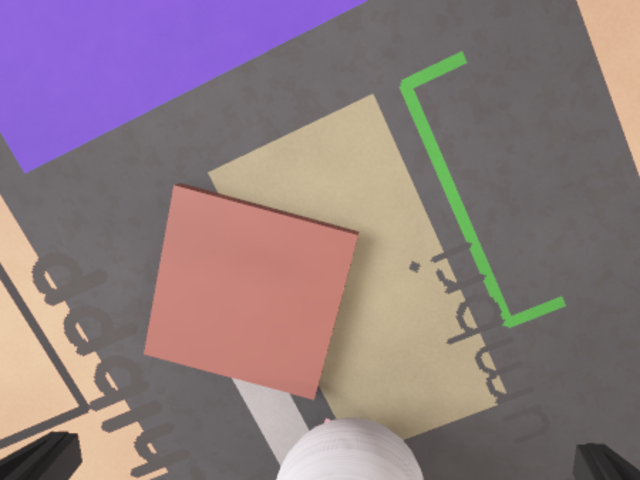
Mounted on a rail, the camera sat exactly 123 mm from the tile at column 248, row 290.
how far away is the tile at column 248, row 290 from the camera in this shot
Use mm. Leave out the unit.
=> 123
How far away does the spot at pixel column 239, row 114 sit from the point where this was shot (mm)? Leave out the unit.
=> 118
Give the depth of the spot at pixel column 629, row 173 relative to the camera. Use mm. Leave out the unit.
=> 109
